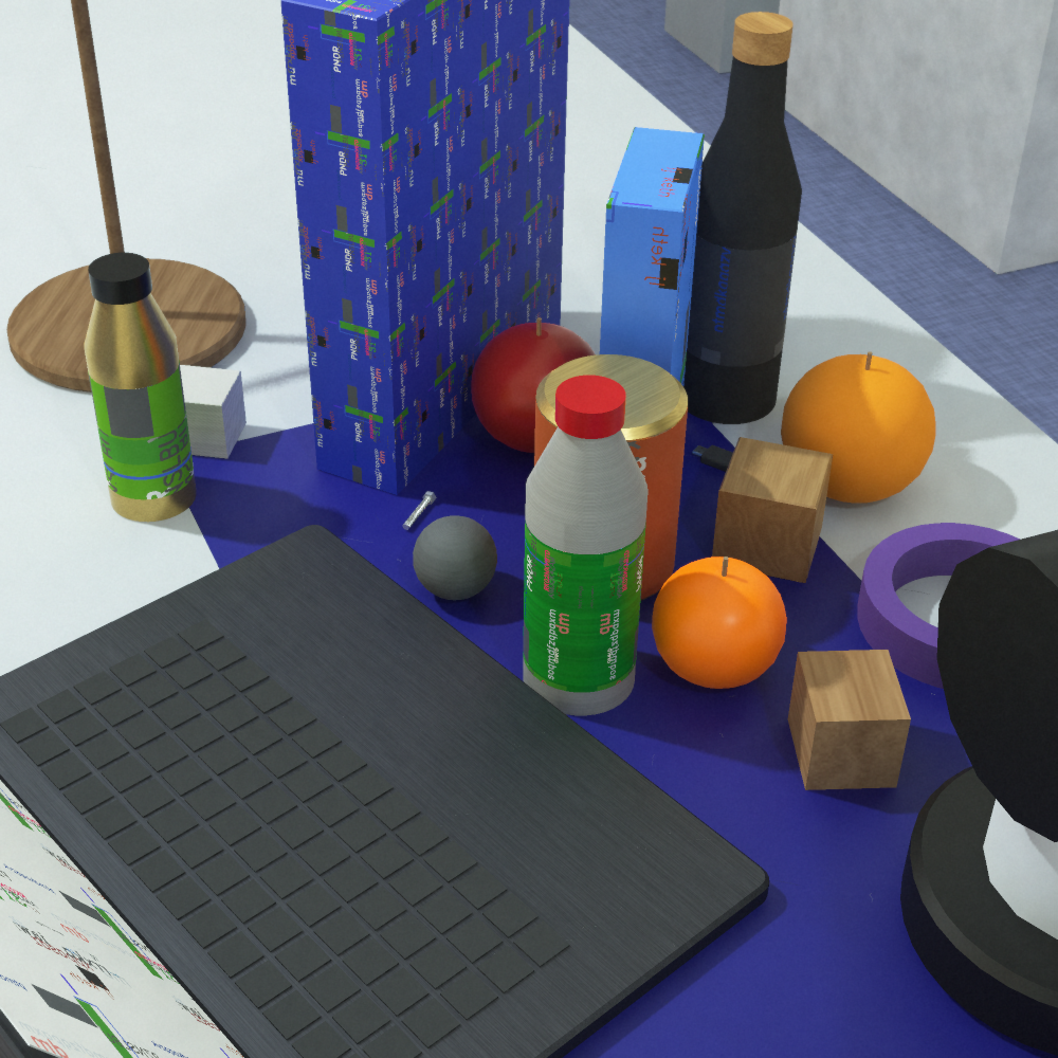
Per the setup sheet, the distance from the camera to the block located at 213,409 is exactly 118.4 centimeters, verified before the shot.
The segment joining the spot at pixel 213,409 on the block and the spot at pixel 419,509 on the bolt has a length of 16.4 centimeters.
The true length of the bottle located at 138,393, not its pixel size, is 18.6 centimeters.
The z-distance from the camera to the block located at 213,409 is 118.4 centimeters.
